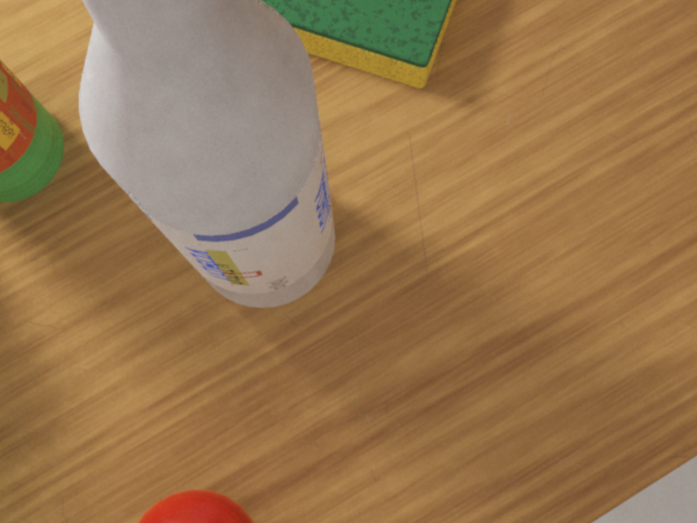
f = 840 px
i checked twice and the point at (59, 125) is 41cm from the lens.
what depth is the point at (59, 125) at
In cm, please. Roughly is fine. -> It's 41cm.
